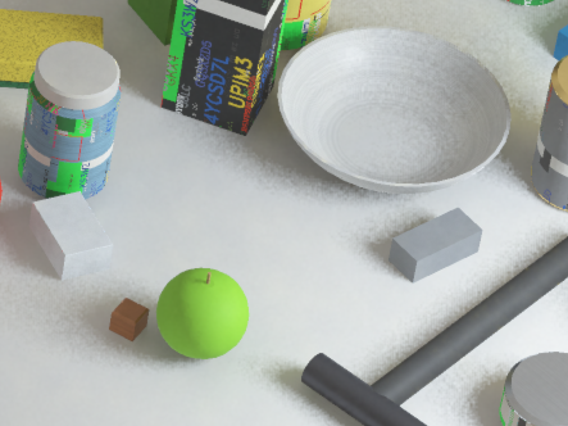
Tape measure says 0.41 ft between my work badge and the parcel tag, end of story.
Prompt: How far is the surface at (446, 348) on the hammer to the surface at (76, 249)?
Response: approximately 0.9 ft

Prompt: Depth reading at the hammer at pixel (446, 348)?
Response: approximately 15.7 ft

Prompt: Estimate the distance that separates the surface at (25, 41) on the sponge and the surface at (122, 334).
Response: approximately 1 ft

